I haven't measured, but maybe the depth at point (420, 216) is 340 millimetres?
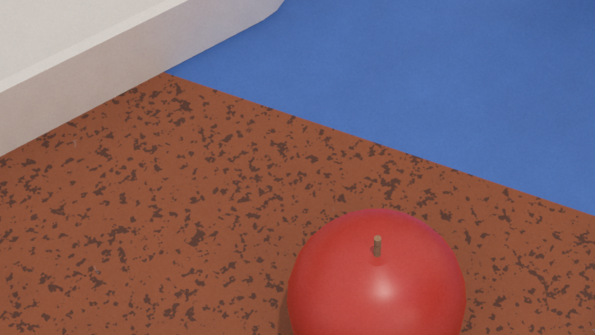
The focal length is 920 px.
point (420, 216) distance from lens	392 millimetres
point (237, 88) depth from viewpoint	445 millimetres
